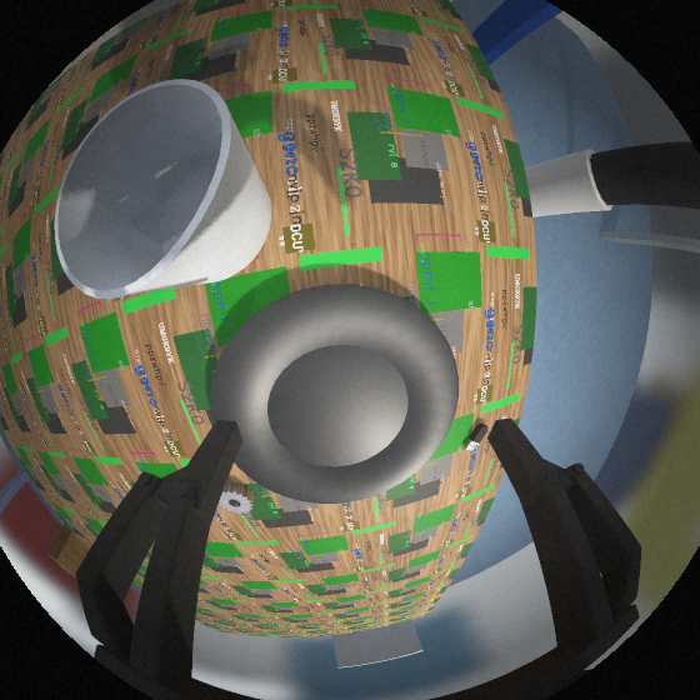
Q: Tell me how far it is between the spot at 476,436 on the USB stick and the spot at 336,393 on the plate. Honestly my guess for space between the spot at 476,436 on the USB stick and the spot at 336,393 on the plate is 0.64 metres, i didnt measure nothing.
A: 0.157 metres
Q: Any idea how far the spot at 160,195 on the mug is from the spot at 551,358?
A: 1.902 metres
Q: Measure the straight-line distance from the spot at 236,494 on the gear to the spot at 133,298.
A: 0.196 metres
